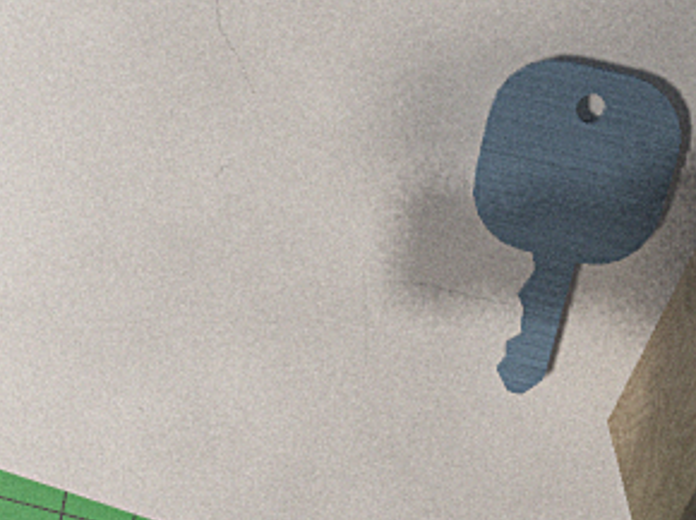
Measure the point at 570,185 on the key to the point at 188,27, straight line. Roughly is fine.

6 centimetres

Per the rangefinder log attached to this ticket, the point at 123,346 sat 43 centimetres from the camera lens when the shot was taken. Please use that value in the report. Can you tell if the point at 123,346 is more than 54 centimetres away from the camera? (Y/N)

N

